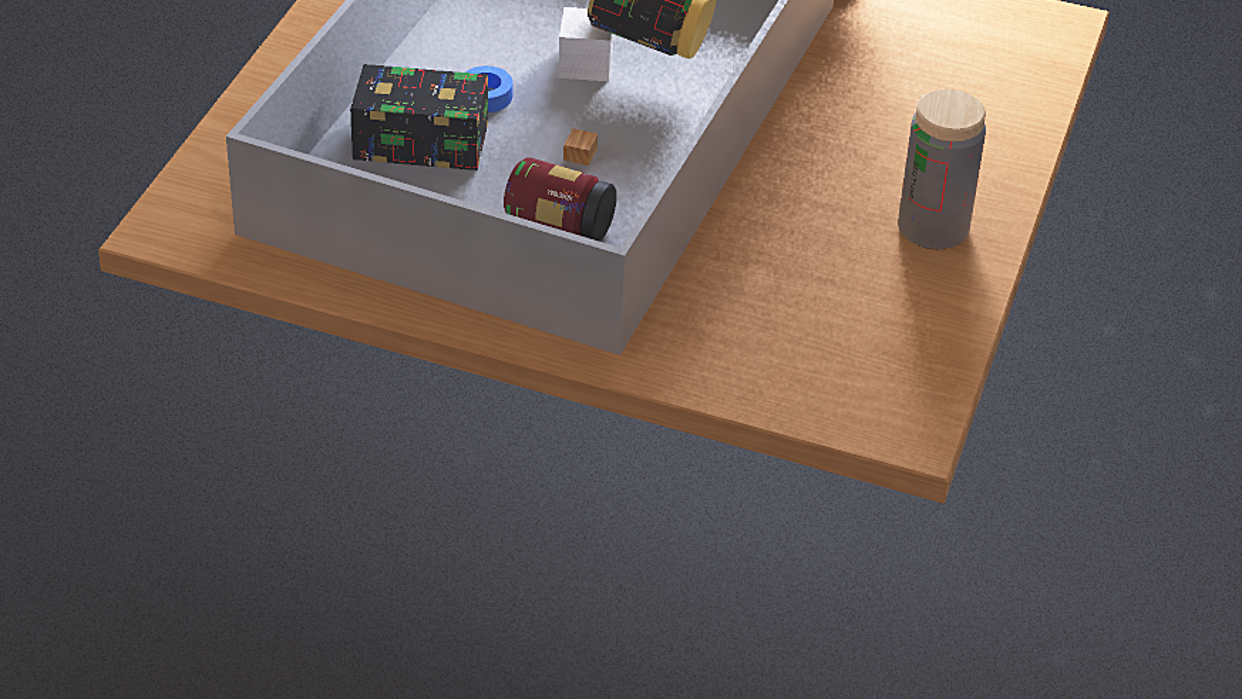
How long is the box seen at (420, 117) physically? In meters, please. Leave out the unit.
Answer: 0.13
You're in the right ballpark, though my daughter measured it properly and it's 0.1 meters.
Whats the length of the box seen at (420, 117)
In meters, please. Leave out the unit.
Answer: 0.1
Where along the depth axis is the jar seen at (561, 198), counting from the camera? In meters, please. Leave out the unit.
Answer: 1.69
